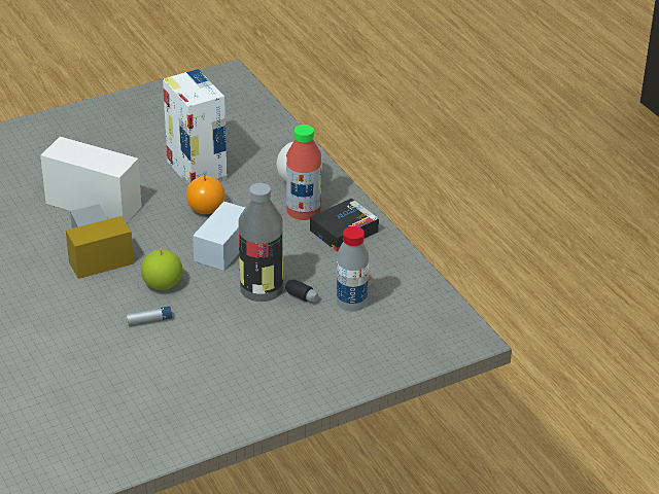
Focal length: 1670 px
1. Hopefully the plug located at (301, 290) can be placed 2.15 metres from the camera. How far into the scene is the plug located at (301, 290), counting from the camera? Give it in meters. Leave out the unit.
2.45
